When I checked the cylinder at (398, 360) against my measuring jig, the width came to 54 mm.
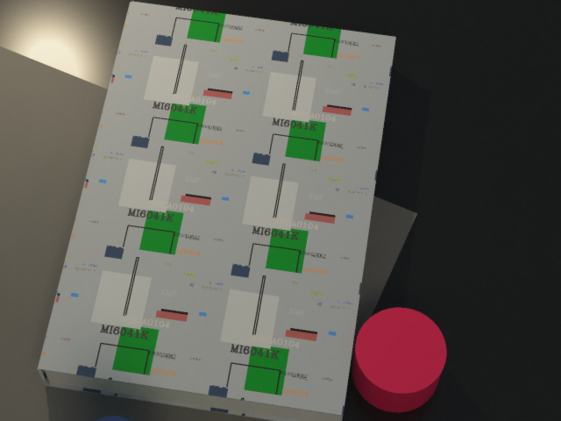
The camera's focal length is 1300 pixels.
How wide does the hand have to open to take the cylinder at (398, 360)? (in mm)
54 mm
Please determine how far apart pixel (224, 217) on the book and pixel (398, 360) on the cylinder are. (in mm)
about 146 mm
